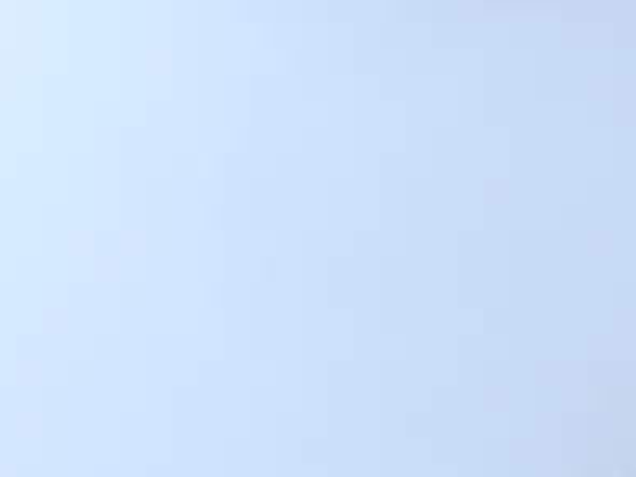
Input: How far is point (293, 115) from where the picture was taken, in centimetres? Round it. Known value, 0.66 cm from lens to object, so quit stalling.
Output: About 28 cm, going by the photo. Is 0.66 cm a typo?
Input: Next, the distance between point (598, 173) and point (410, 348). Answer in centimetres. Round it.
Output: Close to 4 cm.
